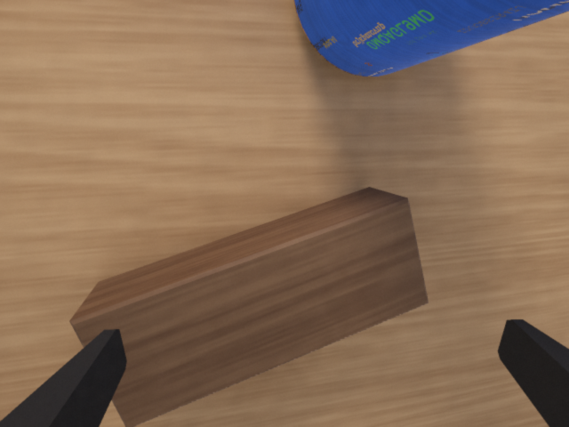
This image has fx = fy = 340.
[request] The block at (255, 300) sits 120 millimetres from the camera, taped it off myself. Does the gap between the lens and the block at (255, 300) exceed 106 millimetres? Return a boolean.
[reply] true
